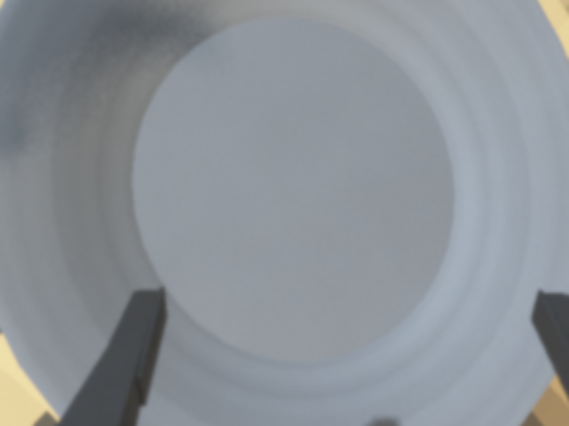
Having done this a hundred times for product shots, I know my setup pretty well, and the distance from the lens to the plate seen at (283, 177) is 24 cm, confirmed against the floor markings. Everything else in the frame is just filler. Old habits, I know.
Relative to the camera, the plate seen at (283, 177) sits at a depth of 24 cm.
